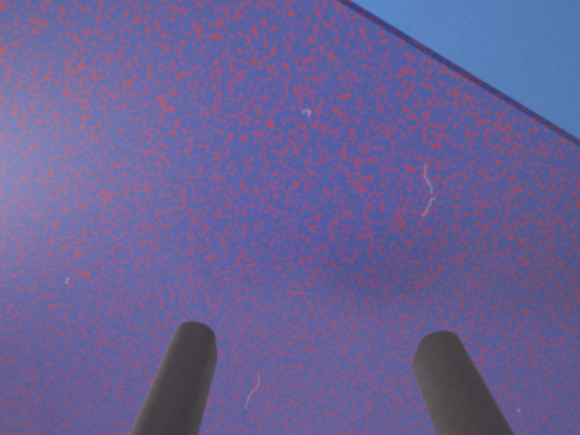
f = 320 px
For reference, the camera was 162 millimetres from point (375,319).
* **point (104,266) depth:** 155 millimetres
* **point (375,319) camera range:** 162 millimetres
